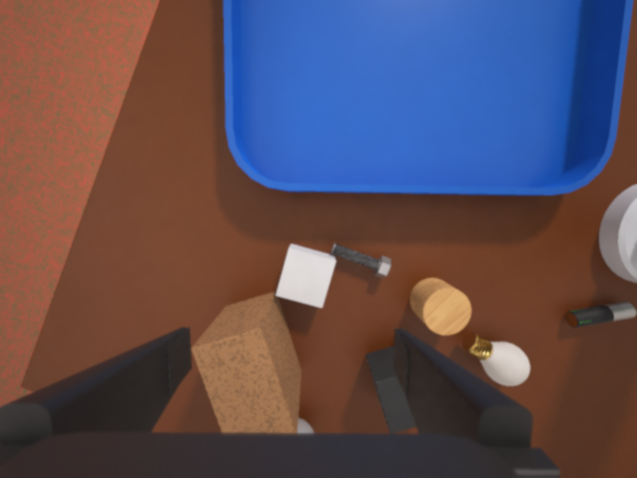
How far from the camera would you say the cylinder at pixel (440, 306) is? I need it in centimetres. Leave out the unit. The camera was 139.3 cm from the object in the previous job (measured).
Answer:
24
